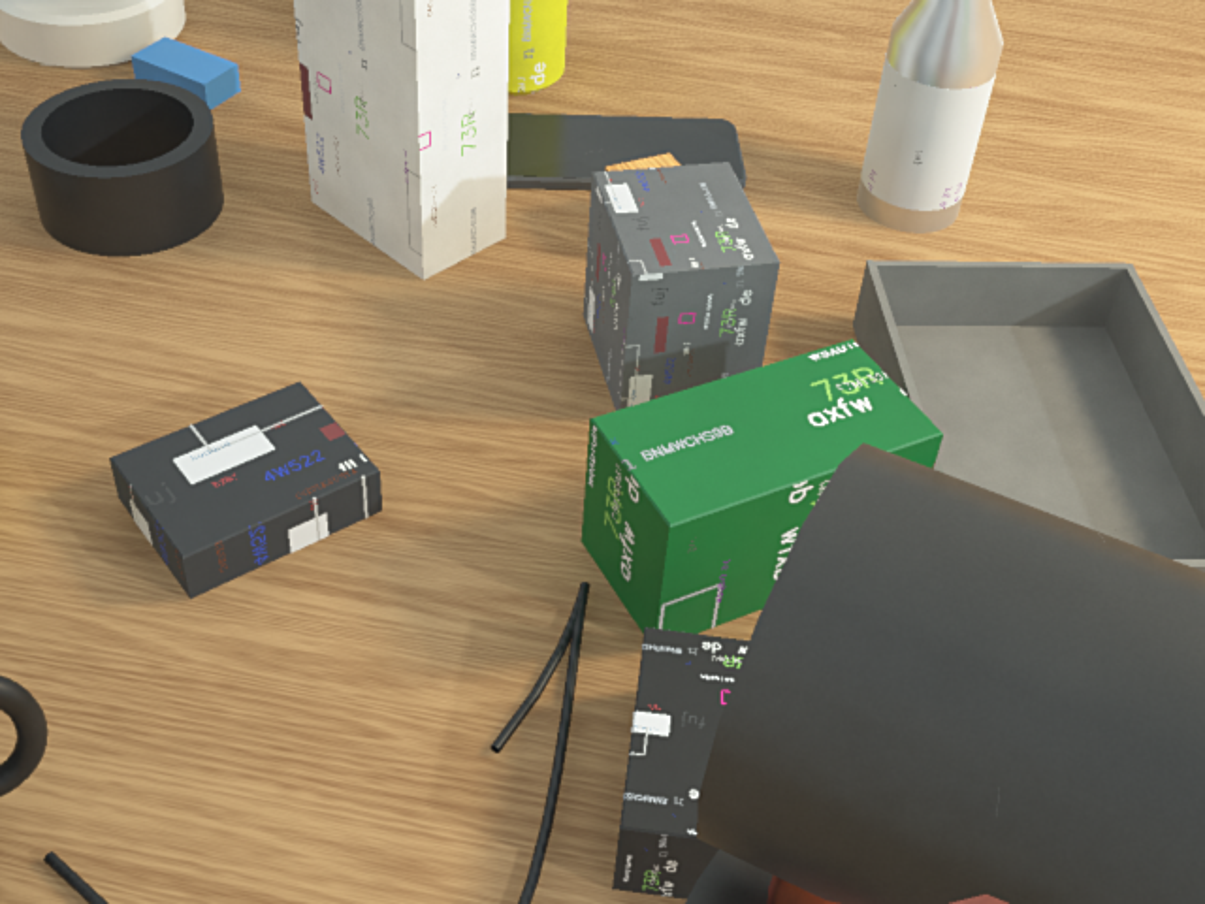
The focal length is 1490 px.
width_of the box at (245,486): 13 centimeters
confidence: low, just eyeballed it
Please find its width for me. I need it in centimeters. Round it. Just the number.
9

